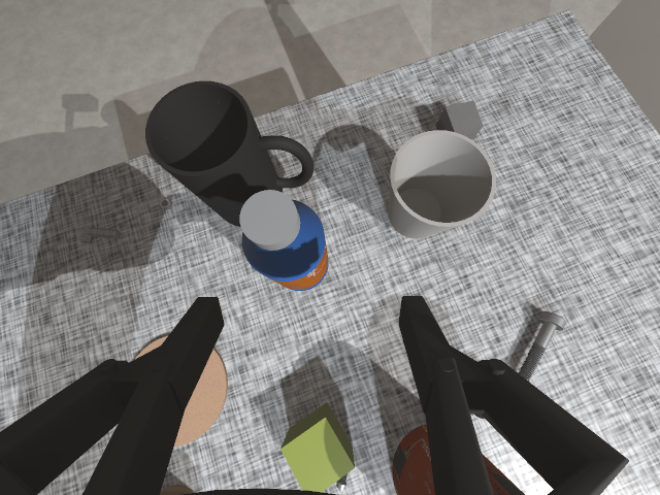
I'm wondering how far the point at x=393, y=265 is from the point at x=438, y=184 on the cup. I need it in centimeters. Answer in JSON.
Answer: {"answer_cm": 8.8}
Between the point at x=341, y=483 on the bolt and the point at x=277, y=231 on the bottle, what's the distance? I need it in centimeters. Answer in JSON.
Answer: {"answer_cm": 22.3}
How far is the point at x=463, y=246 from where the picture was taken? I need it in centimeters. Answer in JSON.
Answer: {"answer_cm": 28.9}
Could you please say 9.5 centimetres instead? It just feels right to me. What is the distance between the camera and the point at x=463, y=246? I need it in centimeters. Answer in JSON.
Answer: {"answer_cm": 28.9}
